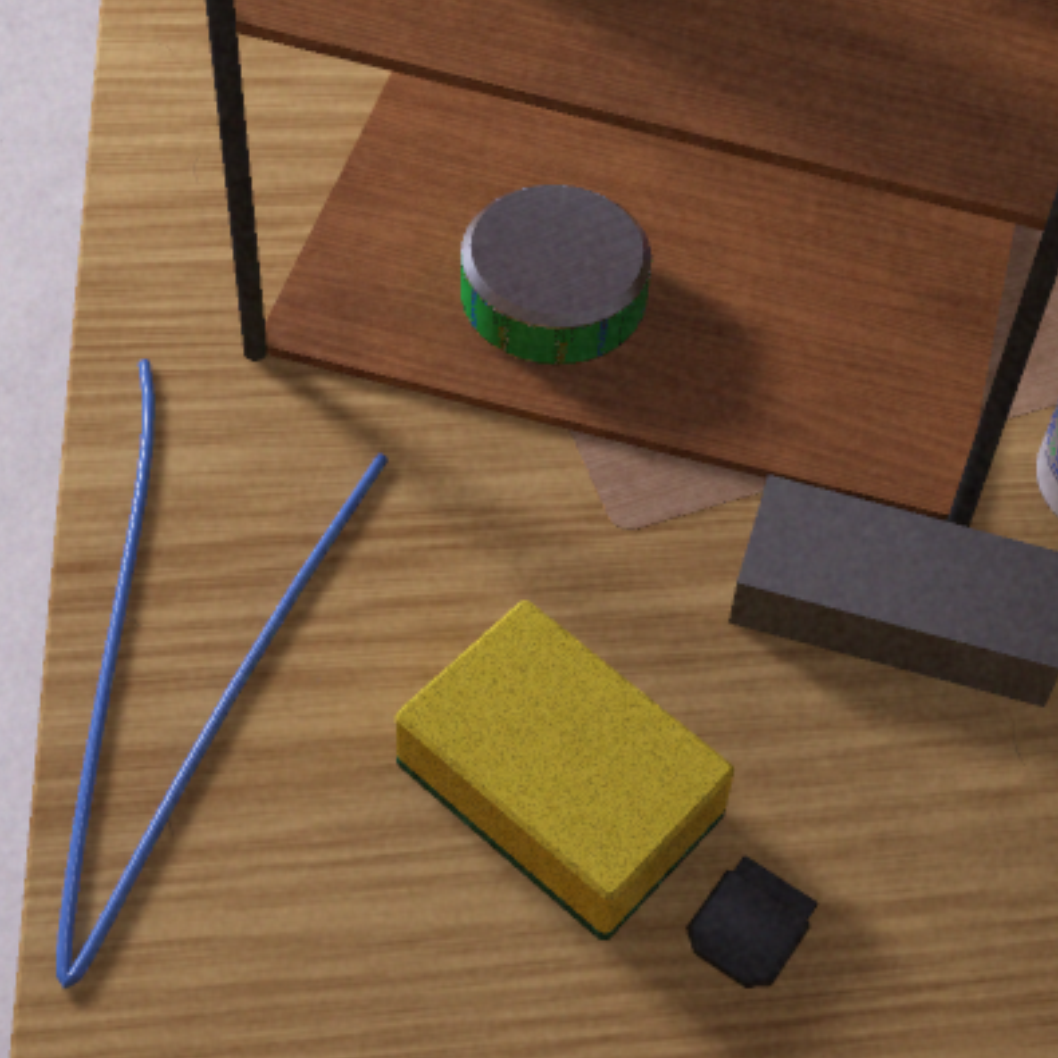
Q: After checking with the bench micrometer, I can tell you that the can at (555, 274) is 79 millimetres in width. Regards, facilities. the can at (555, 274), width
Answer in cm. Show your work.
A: True size ≈ 7.9 cm (given)
So the width is 7.9 cm.
